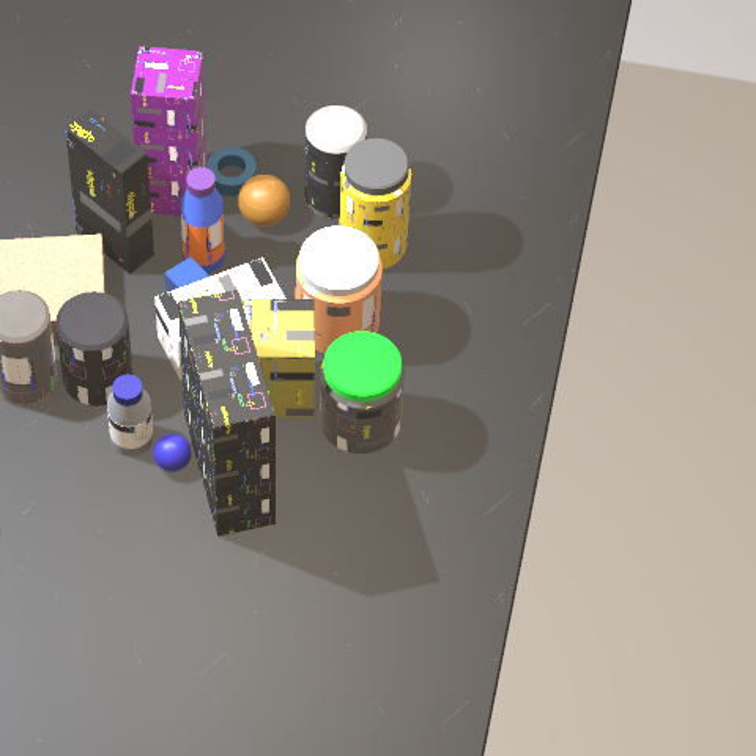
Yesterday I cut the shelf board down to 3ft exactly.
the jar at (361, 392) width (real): 0.3ft.
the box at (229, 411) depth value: 8.3ft.
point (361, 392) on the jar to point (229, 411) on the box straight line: 0.6ft.
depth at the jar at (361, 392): 8.7ft.
